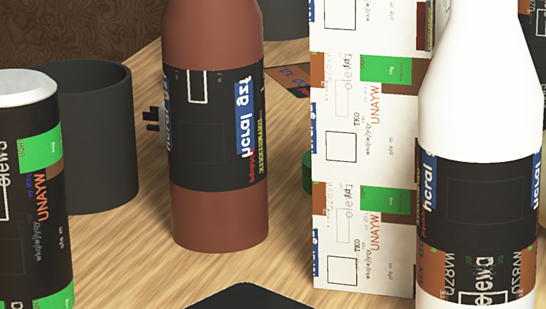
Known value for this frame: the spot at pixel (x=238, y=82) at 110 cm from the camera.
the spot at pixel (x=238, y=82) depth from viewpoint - 110 cm
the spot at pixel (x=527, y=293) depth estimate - 94 cm
